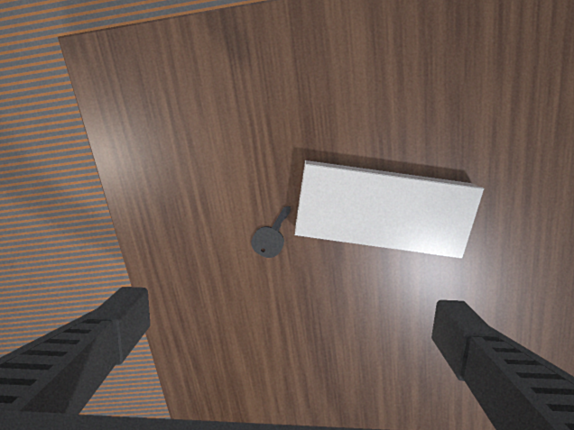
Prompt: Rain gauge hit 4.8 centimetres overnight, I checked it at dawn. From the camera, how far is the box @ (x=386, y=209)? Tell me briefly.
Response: Roughly 27 centimetres.

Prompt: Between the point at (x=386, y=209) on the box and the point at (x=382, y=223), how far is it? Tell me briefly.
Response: That's roughly 1.2 centimetres.

